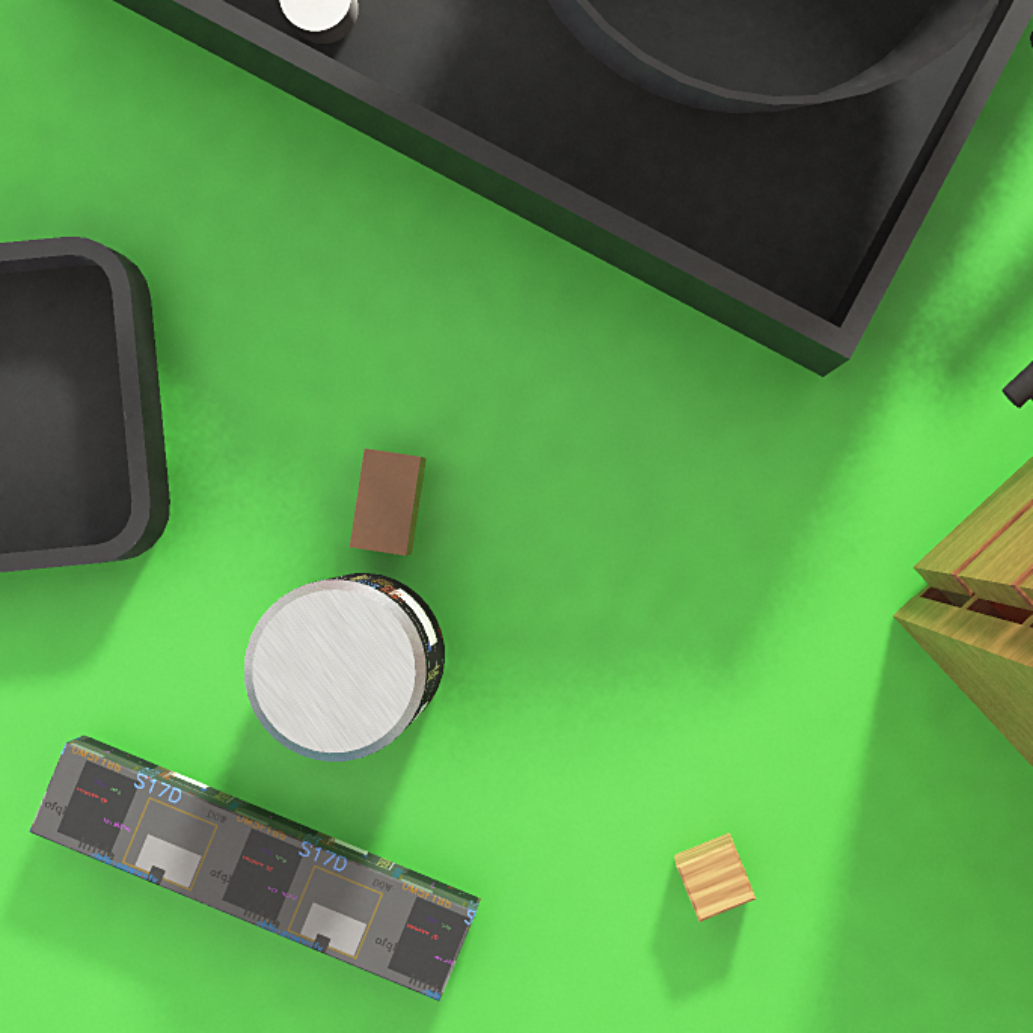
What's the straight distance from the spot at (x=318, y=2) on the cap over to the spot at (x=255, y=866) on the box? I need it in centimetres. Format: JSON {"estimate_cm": 38}
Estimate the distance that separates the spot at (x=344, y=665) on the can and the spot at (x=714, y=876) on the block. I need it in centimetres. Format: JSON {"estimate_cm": 19.7}
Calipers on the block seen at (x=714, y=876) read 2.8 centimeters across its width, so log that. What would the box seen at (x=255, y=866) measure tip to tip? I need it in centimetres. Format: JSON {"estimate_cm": 20.5}
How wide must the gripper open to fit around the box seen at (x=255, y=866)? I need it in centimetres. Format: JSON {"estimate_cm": 5}
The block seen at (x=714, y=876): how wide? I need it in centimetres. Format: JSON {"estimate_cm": 2.8}
